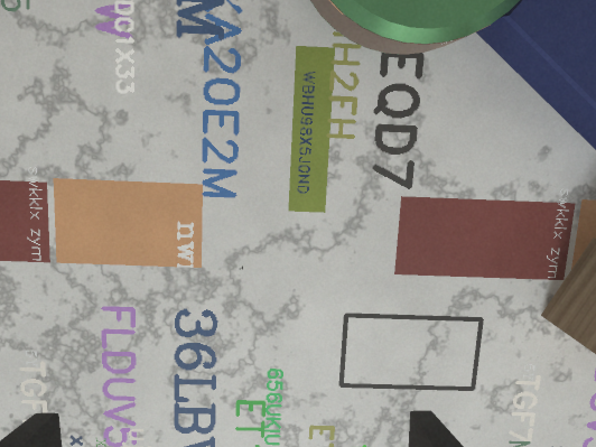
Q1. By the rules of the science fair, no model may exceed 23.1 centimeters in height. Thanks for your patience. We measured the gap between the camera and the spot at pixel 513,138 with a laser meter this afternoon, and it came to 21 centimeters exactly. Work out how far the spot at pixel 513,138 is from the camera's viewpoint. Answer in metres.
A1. Measured from the camera, the spot at pixel 513,138 is 0.21 m away.

